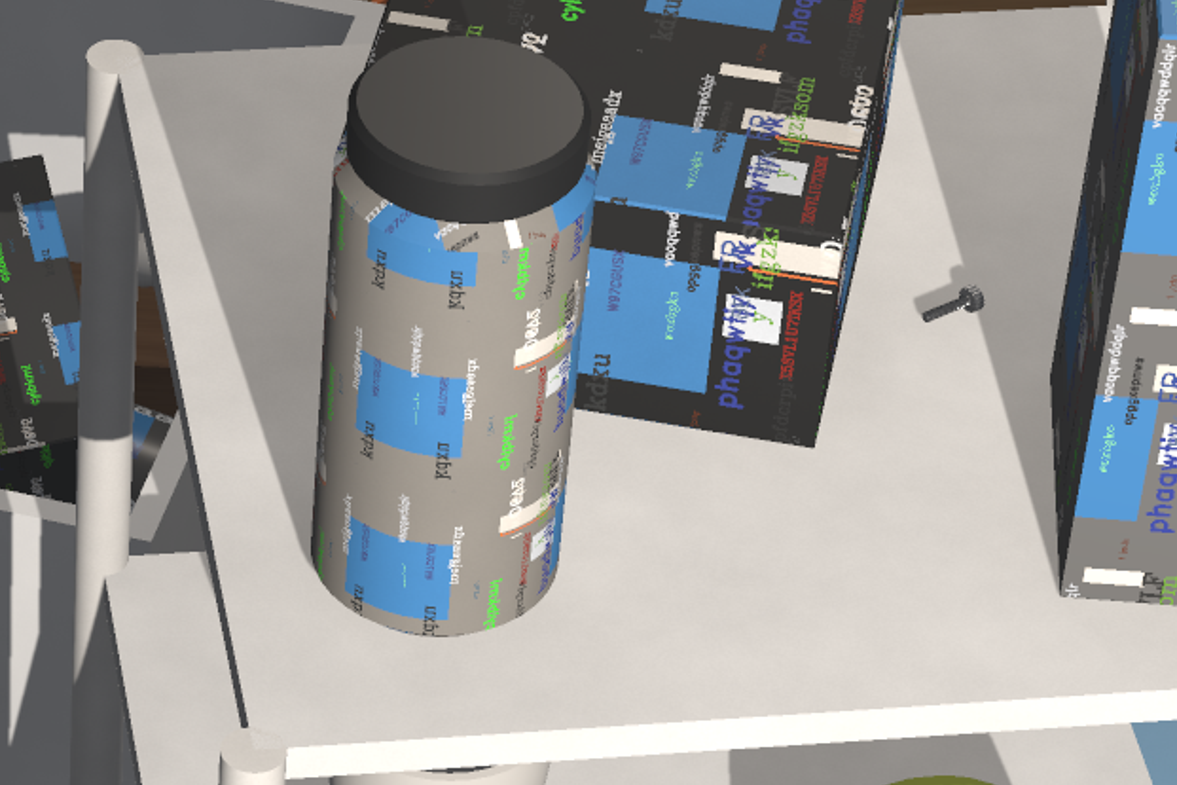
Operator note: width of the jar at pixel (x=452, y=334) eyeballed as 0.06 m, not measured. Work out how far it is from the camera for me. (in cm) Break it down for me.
Physical size ≈ 6.2 cm
Opposite edges: (325, 329), (579, 344)
Size in pixels = sqrt((579 - 325)^2 + (344 - 329)^2) = 254 px
Focal length ≈ 5770 px
Depth = focal length * physical size / size in pixels = 5770 * 6.2 / 254 = 140.8 cm
